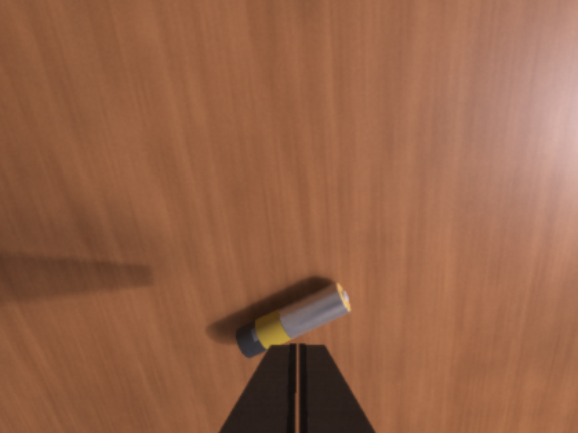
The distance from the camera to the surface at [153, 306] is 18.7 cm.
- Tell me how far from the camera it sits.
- 18.7 cm
